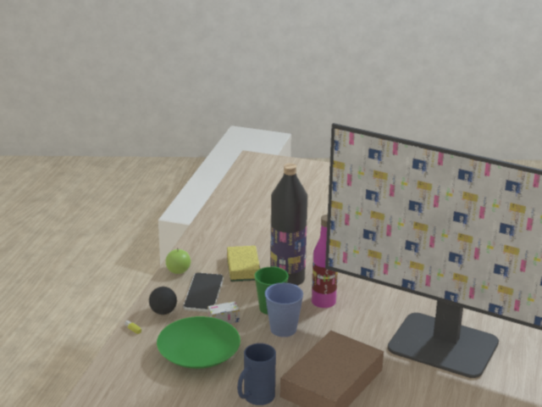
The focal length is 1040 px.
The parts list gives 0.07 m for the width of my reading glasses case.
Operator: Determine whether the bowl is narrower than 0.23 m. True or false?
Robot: true
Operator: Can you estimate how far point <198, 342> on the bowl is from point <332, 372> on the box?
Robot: approx. 0.34 m
